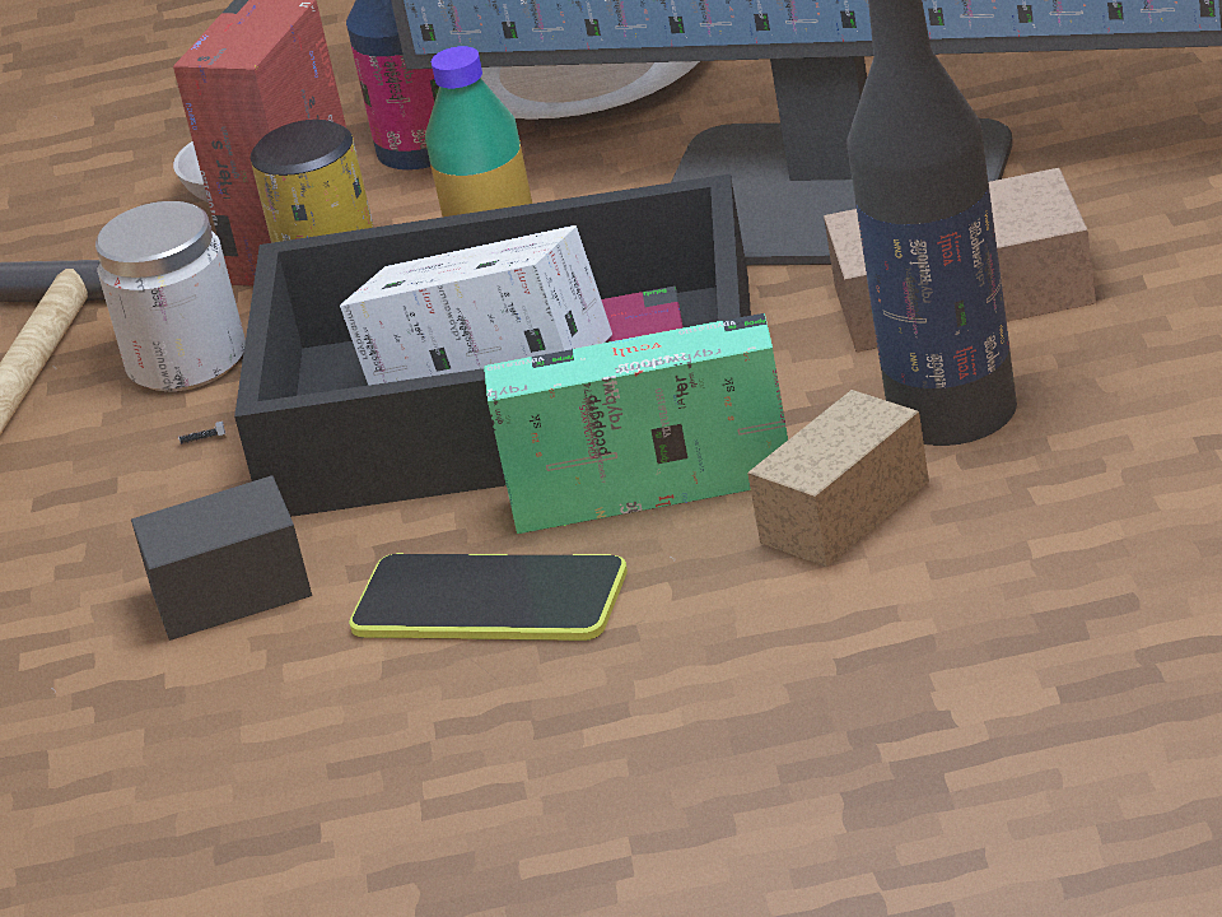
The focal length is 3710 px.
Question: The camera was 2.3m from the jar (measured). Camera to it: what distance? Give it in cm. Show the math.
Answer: Depth = 230.0 cm (as stated)
Answer: 230.0 cm
